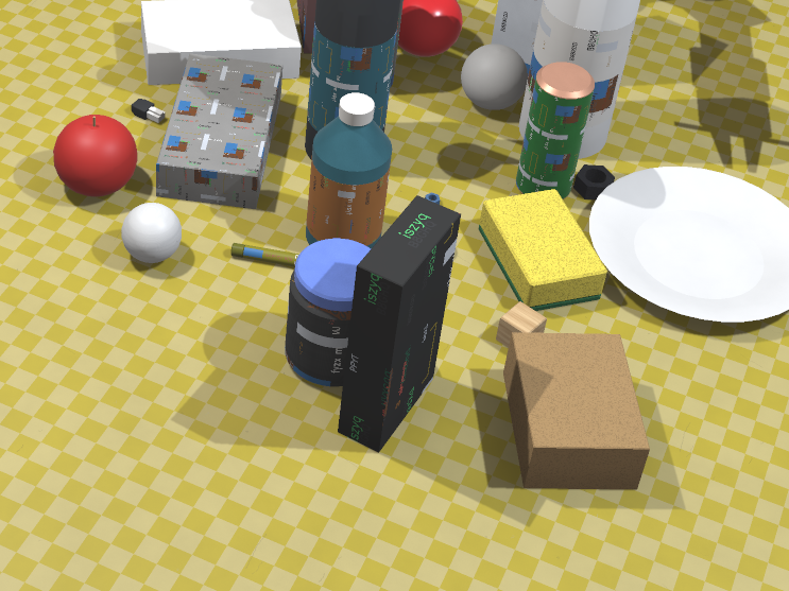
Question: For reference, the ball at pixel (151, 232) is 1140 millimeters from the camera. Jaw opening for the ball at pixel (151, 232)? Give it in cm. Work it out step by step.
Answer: Distance ≈ 114.0 cm (as stated)
Edges: (122, 232), (181, 232)
Span in pixels = 181 - 122 = 59 px
Focal length ≈ 1580 px
True span = distance * span in pixels / focal length = 114.0 * 59 / 1580 = 4.3 cm
